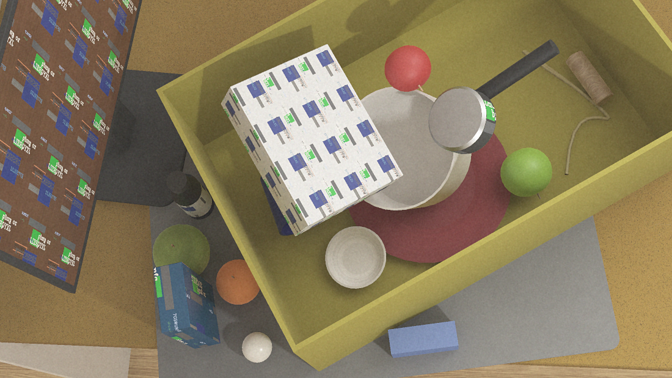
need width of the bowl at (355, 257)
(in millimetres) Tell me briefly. 88 millimetres
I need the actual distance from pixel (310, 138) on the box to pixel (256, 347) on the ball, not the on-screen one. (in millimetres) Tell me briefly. Estimated: 313 millimetres.
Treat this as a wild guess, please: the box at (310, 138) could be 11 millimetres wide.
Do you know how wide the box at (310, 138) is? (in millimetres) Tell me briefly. 164 millimetres wide.
